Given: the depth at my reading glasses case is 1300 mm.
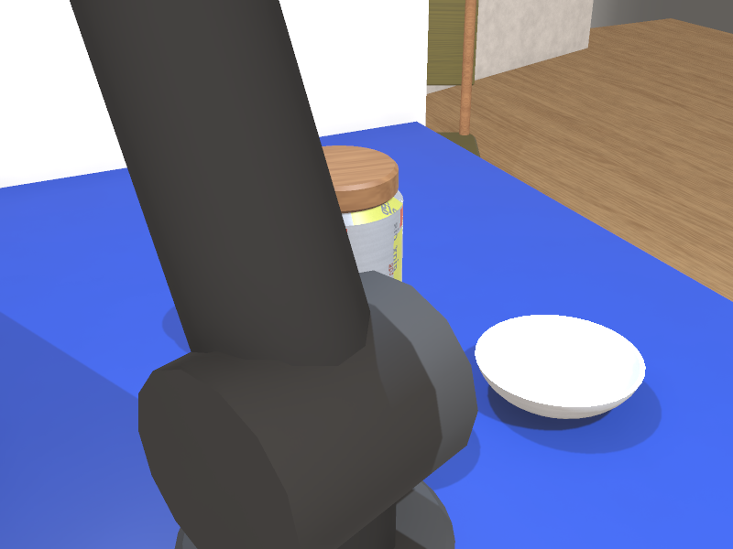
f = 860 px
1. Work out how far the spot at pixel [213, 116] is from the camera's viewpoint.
291 mm.
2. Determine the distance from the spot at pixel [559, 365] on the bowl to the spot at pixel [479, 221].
233 mm.
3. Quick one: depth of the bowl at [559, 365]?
551 mm.
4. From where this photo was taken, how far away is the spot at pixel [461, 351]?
351 mm.
